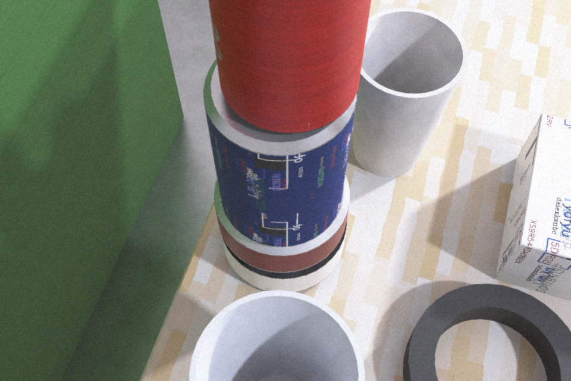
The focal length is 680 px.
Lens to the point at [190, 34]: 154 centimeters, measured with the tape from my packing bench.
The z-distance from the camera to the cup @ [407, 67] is 48 centimeters.
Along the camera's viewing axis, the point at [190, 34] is 154 centimeters out.
